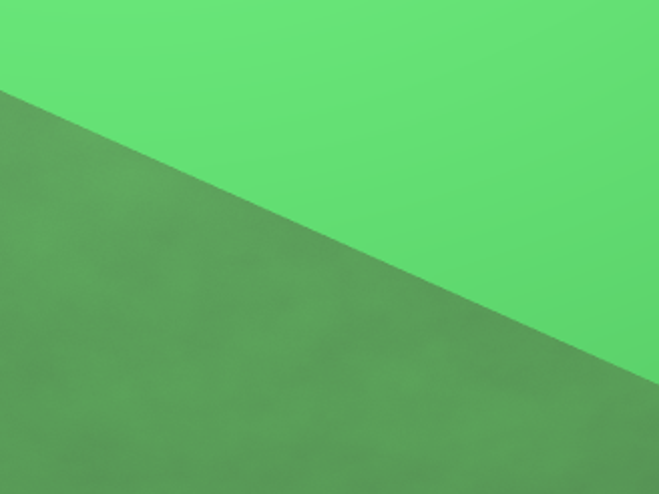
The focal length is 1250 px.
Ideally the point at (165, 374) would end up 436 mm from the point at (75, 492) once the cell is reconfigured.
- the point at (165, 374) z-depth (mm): 424
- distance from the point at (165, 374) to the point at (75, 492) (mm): 75
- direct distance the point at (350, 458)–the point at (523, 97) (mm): 169
